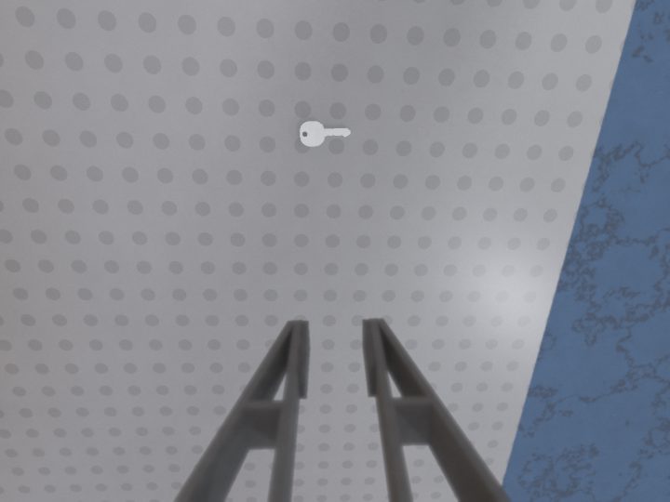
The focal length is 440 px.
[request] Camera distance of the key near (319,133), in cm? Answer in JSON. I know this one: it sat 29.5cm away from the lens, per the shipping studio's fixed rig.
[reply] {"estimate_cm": 29.5}
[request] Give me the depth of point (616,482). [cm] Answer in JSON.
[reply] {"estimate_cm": 151.1}
